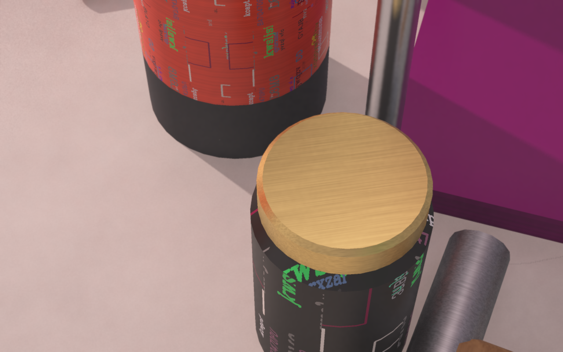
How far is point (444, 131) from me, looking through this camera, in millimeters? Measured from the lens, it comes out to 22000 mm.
22000 mm can't be right. It looks like about 460 mm.

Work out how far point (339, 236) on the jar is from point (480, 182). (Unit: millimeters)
143 mm

